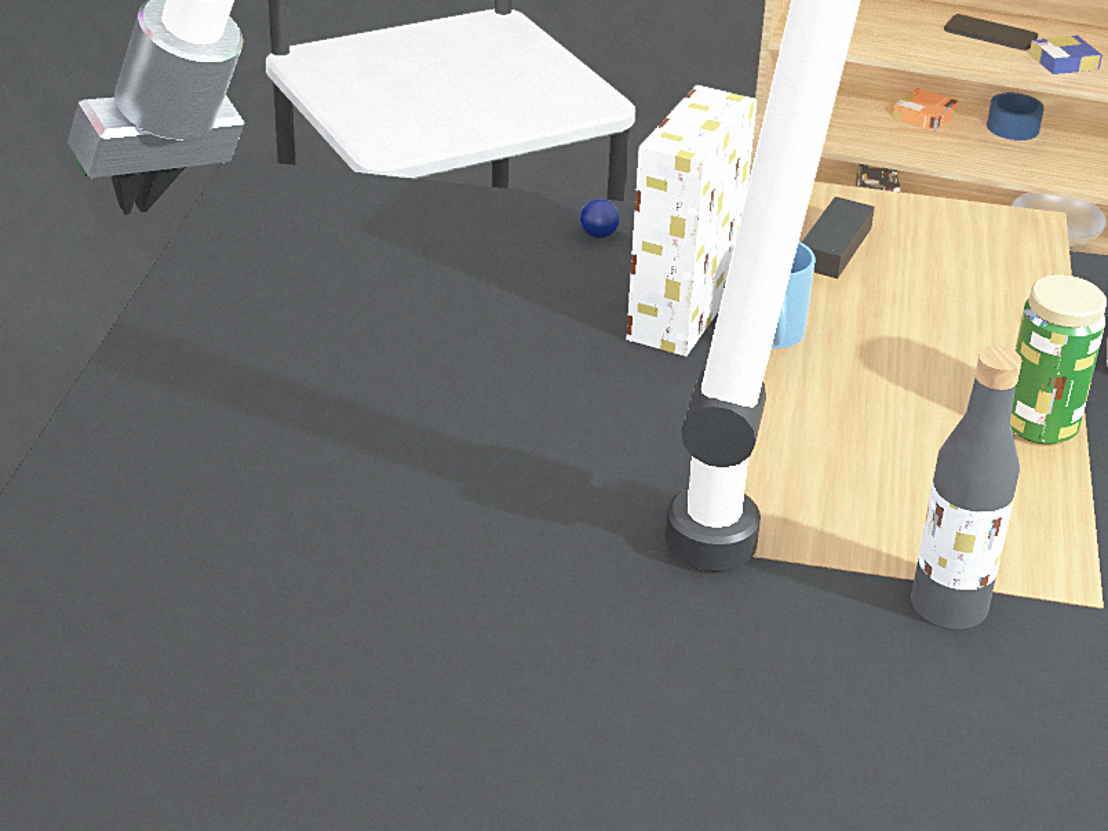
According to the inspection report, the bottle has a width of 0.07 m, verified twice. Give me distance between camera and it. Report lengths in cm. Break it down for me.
Physical size ~ 7.0 cm (given)
Endpoints: (933, 478), (1014, 495)
Apparent size = sqrt((1014 - 933)**2 + (495 - 478)**2) = 83 px
Focal length ~ 1780 px
Depth = focal length * physical size / apparent size = 1780 * 7.0 / 83 = 150.1 cm
